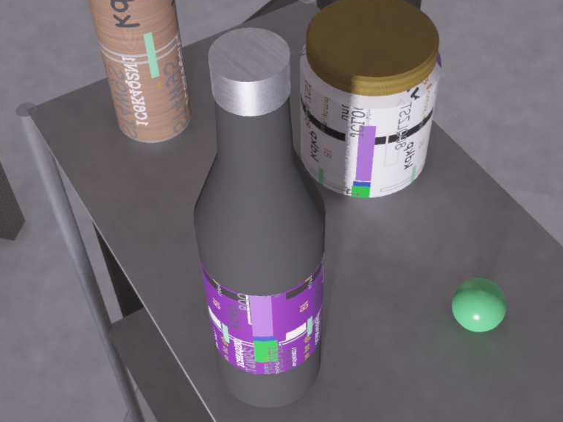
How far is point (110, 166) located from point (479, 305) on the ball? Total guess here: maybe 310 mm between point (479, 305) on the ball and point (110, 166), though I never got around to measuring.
271 mm
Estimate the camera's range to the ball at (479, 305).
476 mm
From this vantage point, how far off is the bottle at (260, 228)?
353 mm
